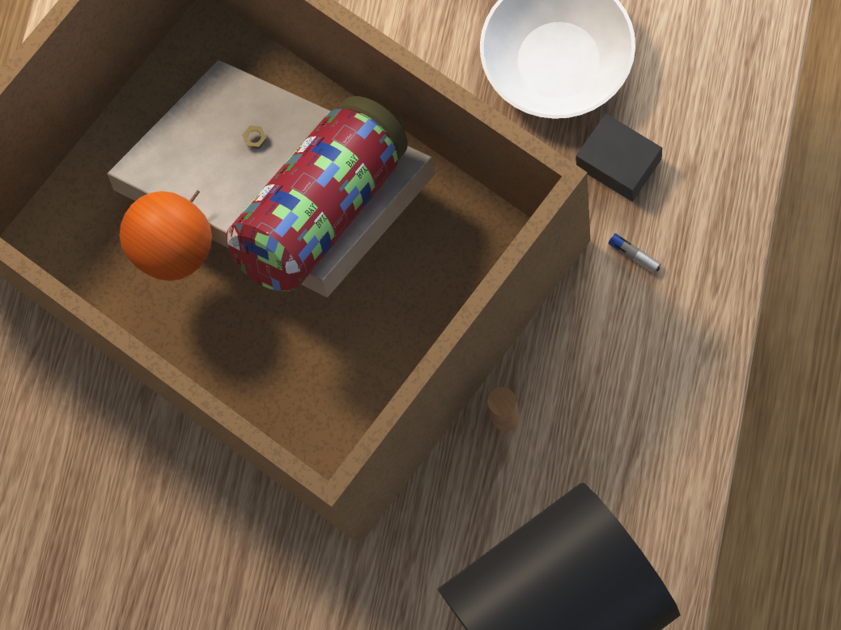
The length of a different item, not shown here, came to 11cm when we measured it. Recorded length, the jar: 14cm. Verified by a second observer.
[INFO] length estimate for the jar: 14cm.
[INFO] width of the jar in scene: 6cm.
